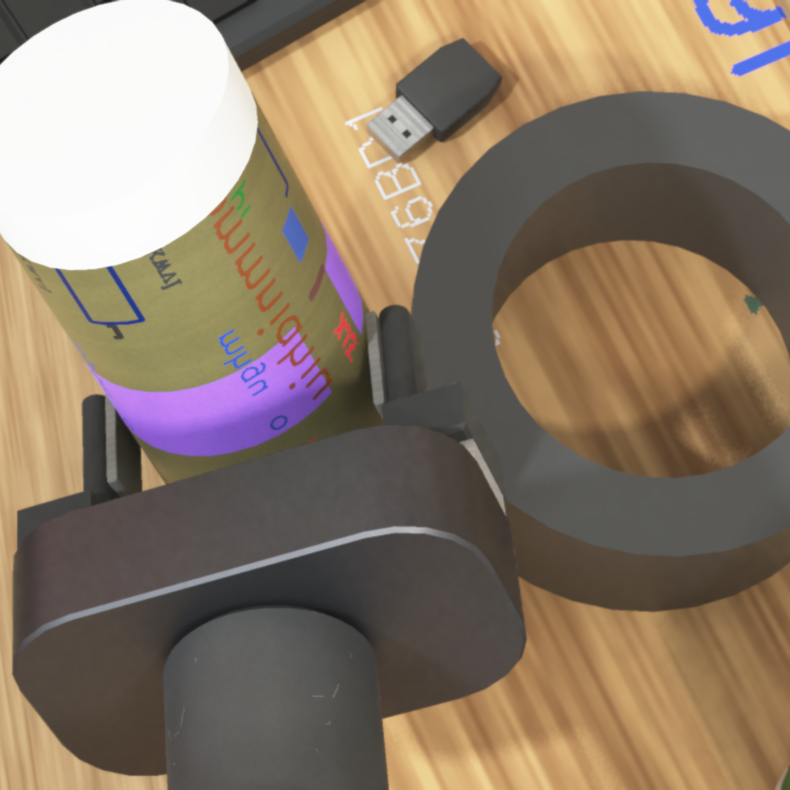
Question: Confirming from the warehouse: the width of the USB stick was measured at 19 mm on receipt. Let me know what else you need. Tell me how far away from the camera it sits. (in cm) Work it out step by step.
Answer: Real size = 1.9 cm, as given
Opposite edges: (408, 73), (456, 131)
Size in the image = √((456 - 408)² + (131 - 73)²) = 75 px
Focal length ≈ 2990 px
Distance from the camera = focal length × real size / size in the image = 2990 × 1.9 / 75 = 75.7 cm
